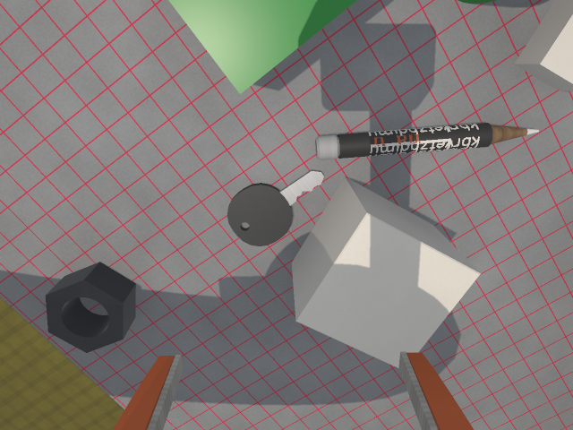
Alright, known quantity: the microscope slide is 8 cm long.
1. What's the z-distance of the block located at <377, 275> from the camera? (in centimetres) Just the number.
14
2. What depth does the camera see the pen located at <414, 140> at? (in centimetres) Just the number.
16
